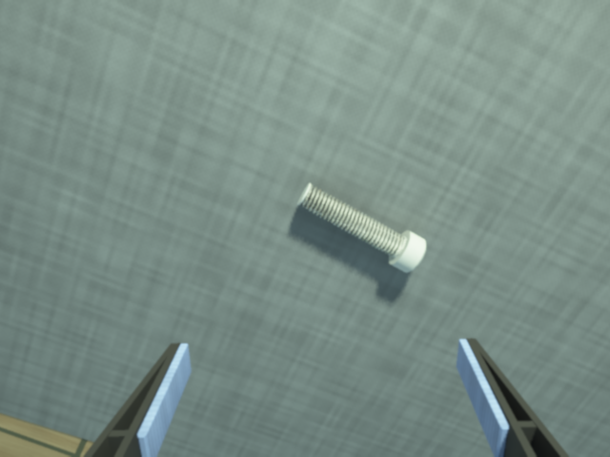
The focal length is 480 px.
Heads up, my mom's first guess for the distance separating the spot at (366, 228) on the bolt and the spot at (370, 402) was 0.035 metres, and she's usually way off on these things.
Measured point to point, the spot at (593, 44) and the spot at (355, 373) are 0.202 metres apart.
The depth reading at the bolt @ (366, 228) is 0.22 metres.
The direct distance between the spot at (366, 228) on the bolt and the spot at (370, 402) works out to 0.117 metres.
